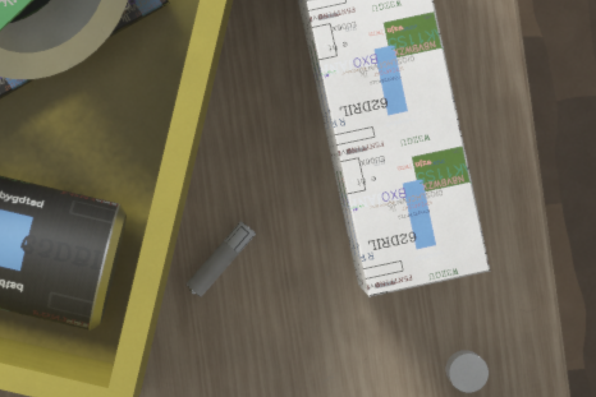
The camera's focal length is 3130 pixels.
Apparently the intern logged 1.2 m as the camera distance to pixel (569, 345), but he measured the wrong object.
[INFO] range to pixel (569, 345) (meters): 2.4
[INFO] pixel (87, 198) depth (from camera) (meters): 1.6
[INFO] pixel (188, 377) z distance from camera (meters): 1.6
